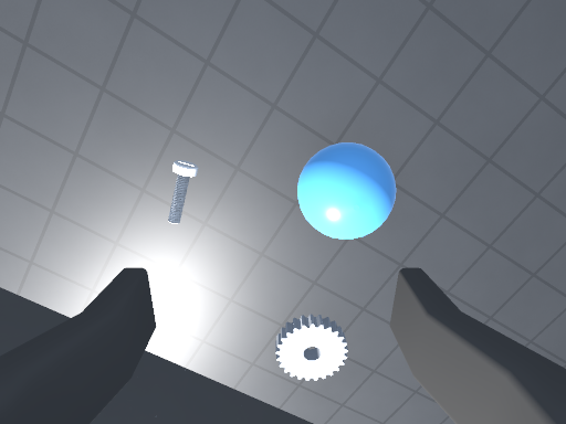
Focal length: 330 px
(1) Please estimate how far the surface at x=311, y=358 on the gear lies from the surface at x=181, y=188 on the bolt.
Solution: Around 0.167 m
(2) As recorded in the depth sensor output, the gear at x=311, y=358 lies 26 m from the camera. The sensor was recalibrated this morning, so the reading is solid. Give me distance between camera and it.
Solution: It looks closer to 0.264 m, so I'd double-check that 26 m.
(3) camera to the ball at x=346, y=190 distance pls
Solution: Around 0.168 m
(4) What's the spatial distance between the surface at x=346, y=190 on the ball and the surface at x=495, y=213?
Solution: Around 0.136 m
